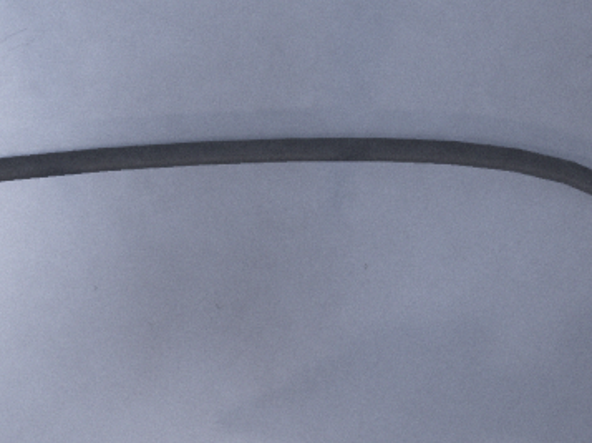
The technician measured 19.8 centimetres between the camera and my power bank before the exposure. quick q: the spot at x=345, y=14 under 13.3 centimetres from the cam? no
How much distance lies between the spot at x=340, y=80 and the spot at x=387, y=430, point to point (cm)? about 9.8 centimetres
